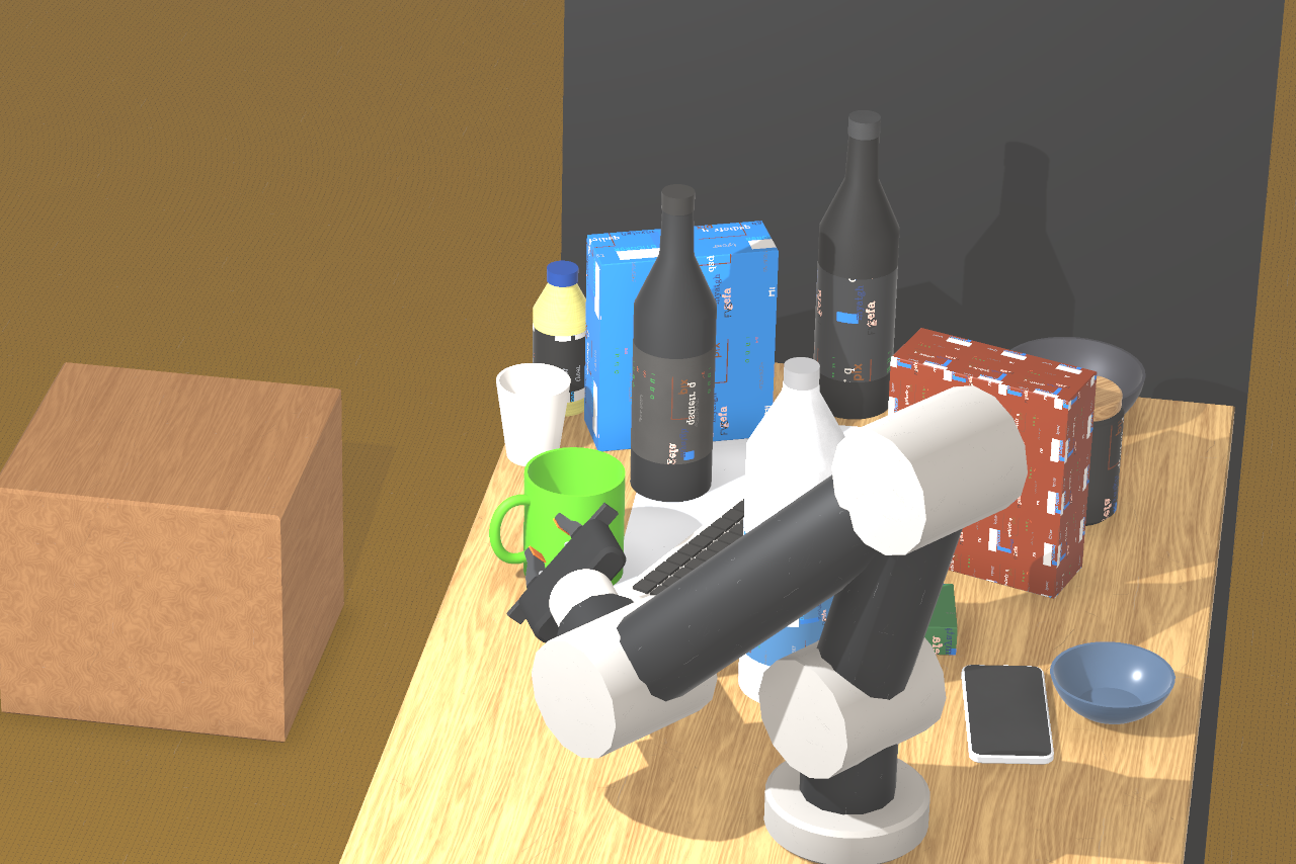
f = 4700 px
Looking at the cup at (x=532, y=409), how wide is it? I'd put it at 0.06 meters.
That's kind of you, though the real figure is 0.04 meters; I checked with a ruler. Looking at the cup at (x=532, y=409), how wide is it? 0.04 meters
